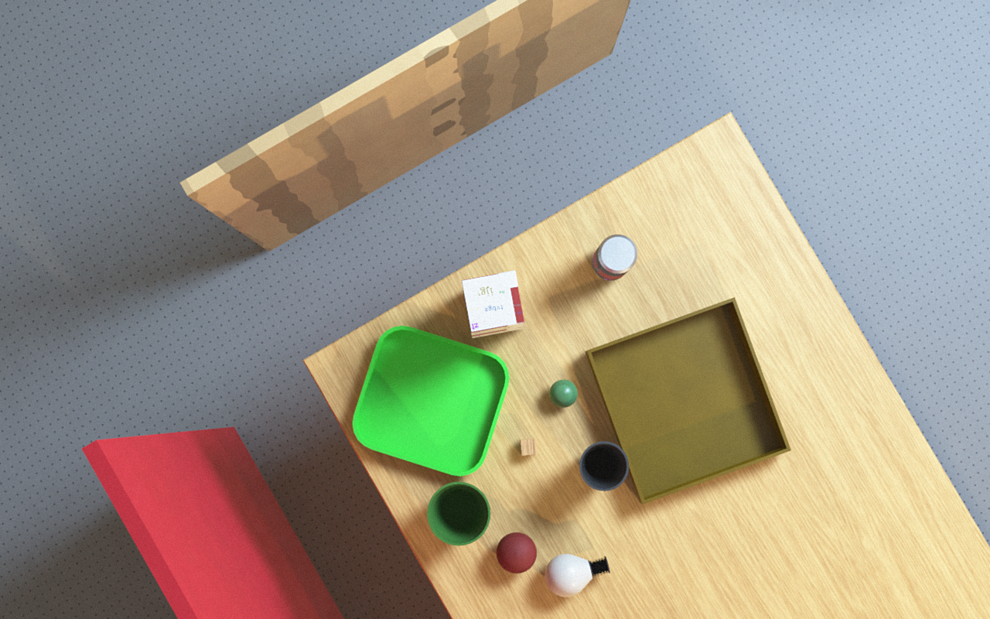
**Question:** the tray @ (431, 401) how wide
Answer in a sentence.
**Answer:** In reality, the tray @ (431, 401) is 0.2m wide.

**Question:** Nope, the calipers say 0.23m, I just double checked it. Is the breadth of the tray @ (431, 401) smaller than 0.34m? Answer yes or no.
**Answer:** Yes

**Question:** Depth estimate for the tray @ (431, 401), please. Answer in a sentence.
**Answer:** The distance between the lens and the tray @ (431, 401) is 2.71m.

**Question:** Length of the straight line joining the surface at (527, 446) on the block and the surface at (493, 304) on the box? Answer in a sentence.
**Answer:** The straight-line distance between the surface at (527, 446) on the block and the surface at (493, 304) on the box is 0.3m.

